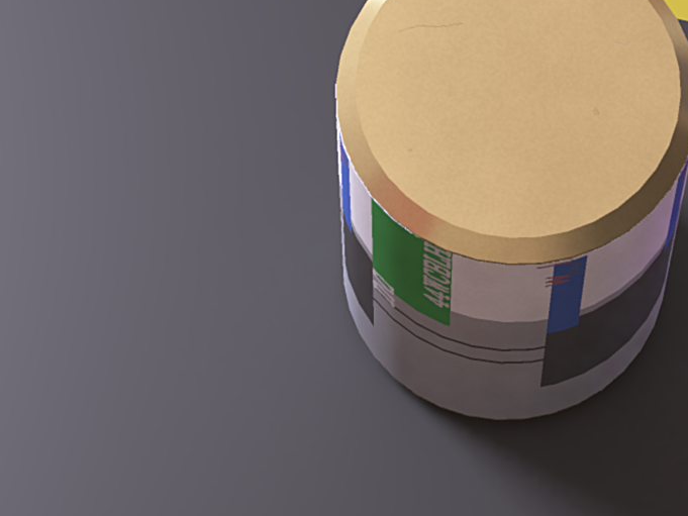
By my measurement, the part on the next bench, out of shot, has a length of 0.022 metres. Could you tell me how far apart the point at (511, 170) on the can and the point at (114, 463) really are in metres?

Roughly 0.143 metres

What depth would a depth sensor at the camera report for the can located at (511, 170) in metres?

Roughly 0.725 metres

